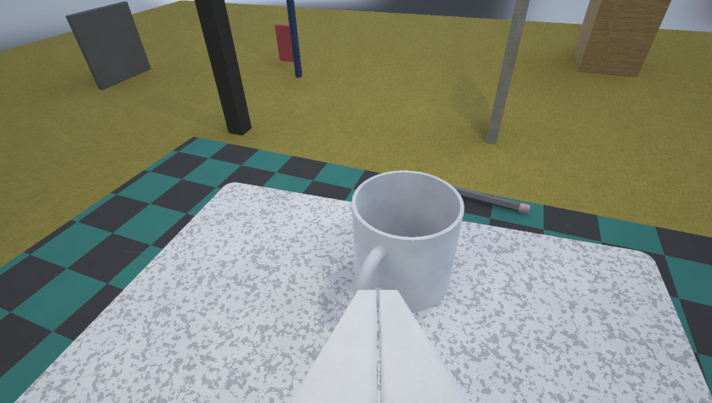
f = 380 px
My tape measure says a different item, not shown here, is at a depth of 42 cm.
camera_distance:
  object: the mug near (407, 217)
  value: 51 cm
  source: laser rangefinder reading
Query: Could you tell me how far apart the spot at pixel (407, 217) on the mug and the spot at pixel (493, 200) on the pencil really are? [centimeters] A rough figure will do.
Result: 17
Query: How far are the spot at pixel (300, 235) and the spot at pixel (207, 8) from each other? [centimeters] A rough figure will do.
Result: 239
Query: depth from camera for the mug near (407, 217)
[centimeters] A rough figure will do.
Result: 51
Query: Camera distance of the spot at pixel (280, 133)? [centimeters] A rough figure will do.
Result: 295
